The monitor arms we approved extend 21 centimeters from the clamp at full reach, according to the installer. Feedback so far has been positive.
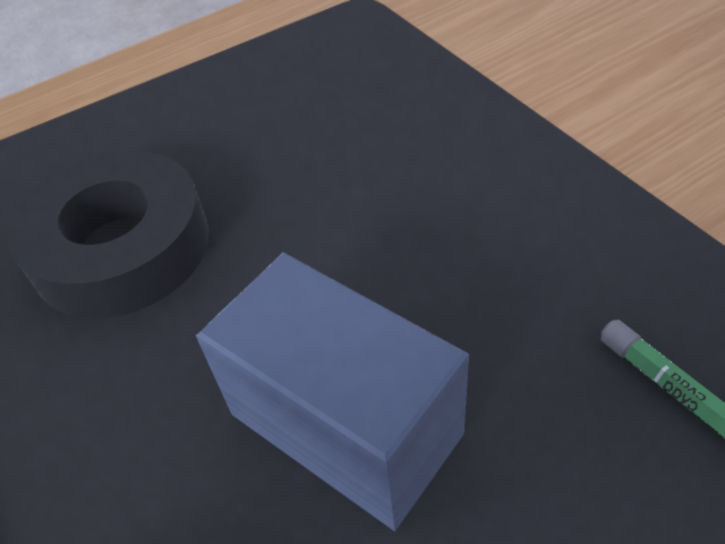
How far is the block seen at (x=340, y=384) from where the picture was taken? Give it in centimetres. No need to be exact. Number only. 16
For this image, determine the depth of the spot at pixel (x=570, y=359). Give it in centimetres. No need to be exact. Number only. 21
